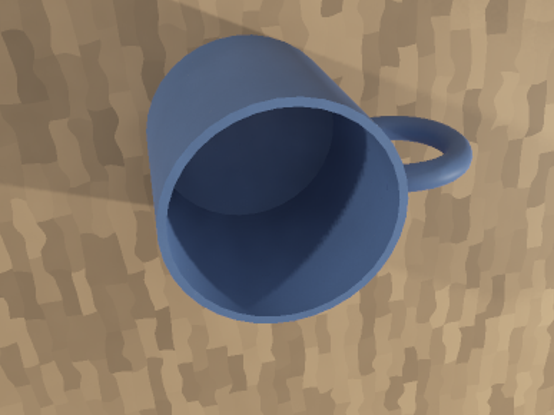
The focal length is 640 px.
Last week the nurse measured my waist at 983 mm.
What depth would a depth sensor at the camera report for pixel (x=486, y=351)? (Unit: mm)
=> Its depth is about 366 mm.
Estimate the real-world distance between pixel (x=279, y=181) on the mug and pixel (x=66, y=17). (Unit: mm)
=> Straight line: 109 mm.
